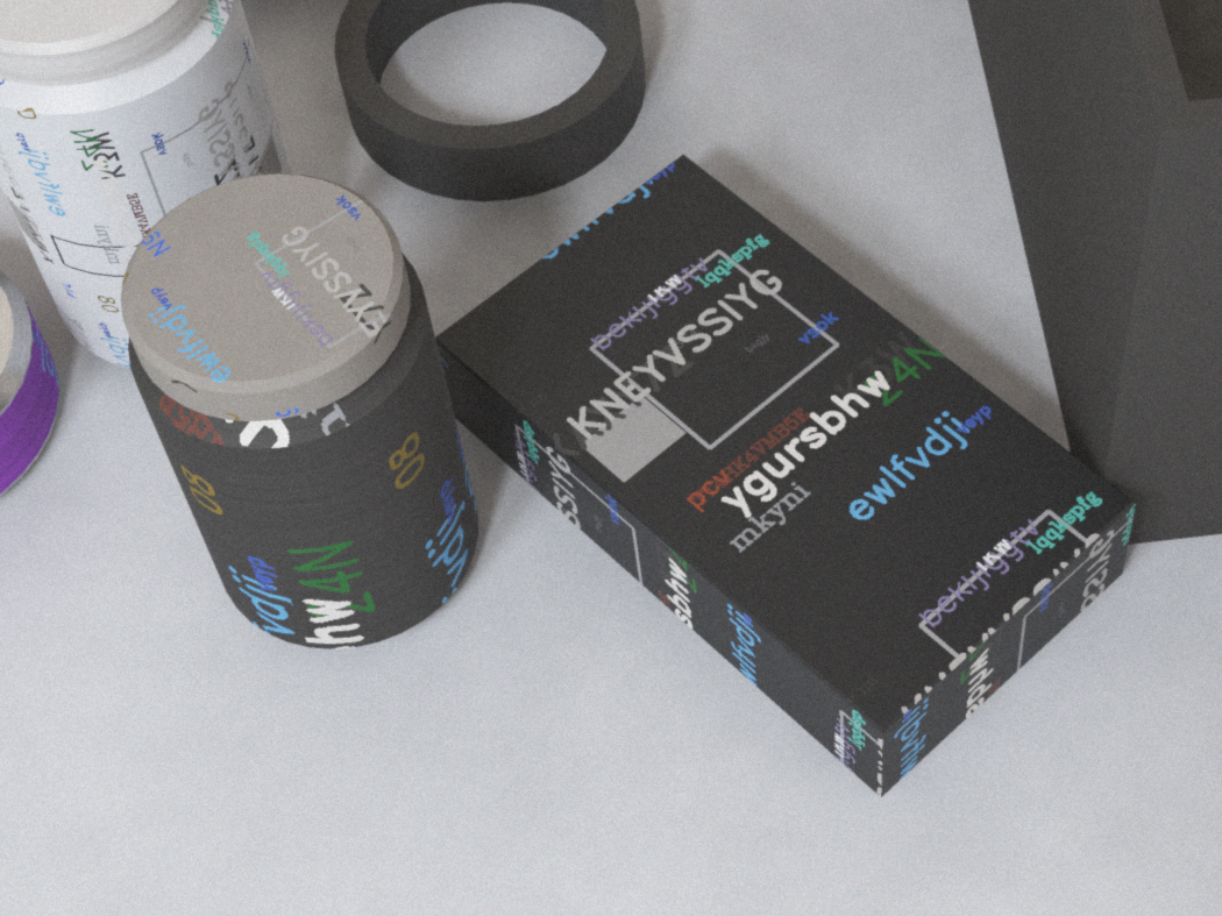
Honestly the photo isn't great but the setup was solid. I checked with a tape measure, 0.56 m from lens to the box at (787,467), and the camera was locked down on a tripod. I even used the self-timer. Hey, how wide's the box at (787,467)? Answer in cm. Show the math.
Depth ≈ 56.0 cm (given)
Edges: (654, 595), (898, 320)
Apparent span = √((898 − 654)² + (595 − 320)²) = 368 px
Focal length ≈ 2310 px
Actual span = depth × apparent span ÷ focal length = 56.0 × 368 ÷ 2310 = 8.9 cm
